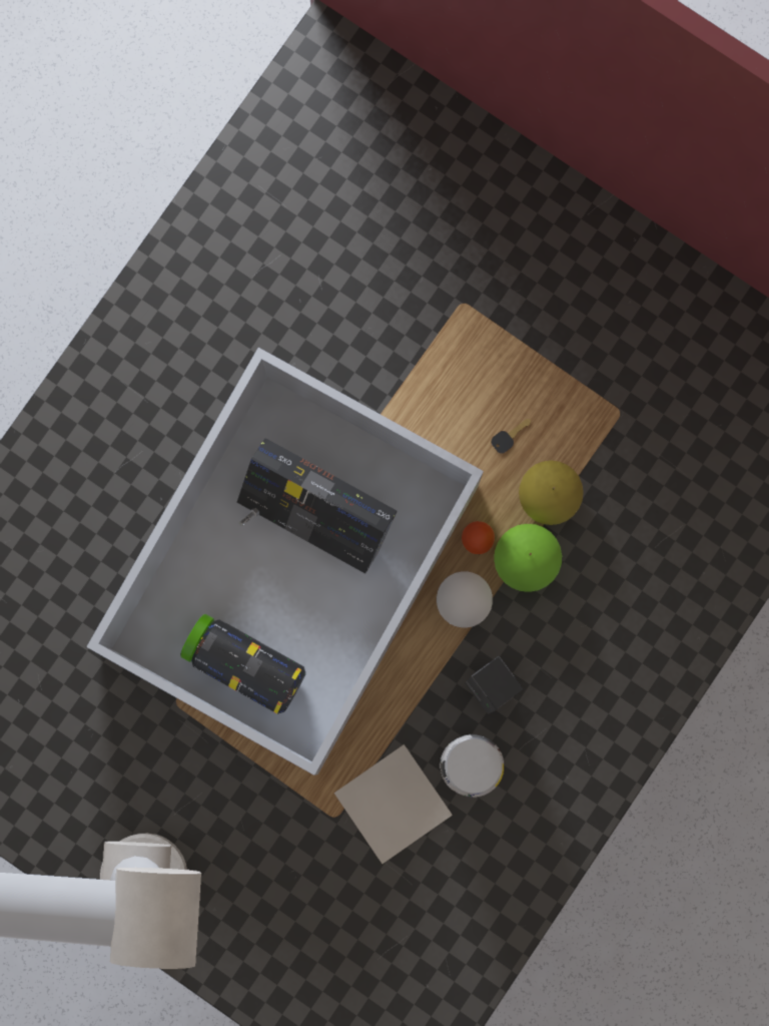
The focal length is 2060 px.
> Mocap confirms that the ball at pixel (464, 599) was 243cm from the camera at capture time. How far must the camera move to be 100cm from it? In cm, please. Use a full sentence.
That would be 143cm.
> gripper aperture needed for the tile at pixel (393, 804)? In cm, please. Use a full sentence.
The width of the tile at pixel (393, 804) is 10cm.
